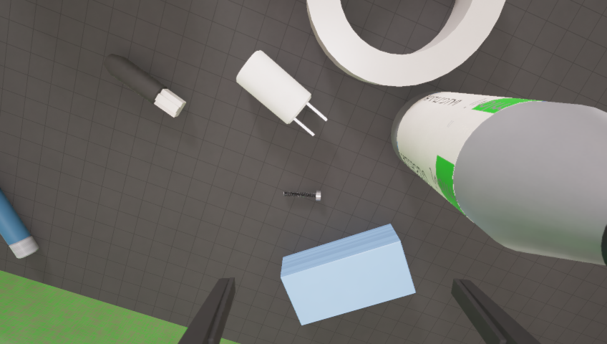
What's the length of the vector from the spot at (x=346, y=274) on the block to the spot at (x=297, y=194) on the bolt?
roughly 6.7 cm
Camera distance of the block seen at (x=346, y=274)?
roughly 21.8 cm
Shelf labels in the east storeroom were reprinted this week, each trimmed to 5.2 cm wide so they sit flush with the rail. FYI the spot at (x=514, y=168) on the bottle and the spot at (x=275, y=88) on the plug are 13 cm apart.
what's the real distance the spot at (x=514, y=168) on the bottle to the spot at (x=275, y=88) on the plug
13 cm
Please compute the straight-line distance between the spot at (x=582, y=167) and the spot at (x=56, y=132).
roughly 28.7 cm
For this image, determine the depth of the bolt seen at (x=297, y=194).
roughly 22.6 cm
